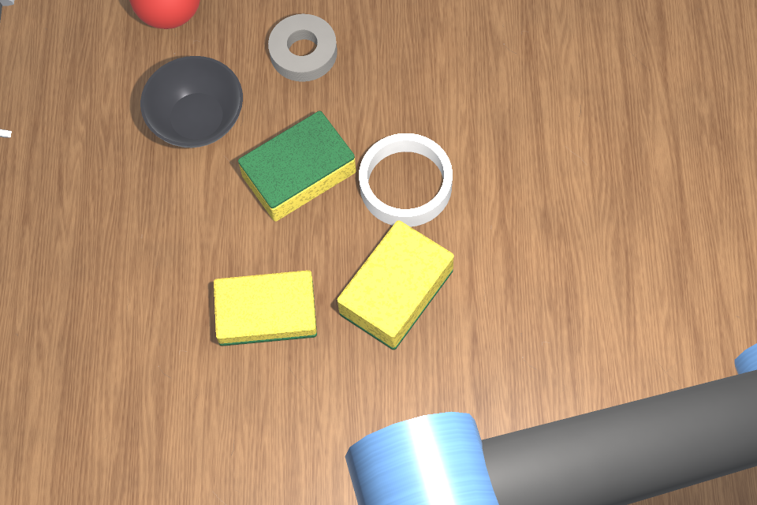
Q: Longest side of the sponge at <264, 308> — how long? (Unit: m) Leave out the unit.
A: 0.09
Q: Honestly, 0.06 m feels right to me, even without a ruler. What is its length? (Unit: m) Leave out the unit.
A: 0.09
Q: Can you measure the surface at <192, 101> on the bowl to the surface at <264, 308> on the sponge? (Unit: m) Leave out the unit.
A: 0.25
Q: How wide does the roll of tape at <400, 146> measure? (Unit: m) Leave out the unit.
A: 0.09
